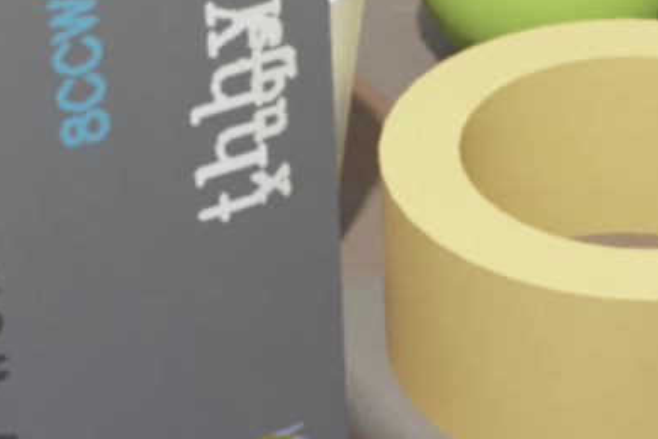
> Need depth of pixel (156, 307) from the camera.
Maybe 13.9 inches.
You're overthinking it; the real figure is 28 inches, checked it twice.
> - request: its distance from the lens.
I'll go with the given 28 inches.
